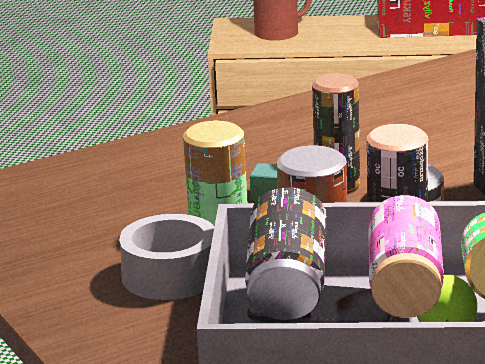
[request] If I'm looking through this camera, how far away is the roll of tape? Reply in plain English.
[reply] The roll of tape sits about 5.8 ft away.
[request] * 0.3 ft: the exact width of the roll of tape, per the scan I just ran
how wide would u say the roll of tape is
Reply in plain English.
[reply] 0.3 ft wide.
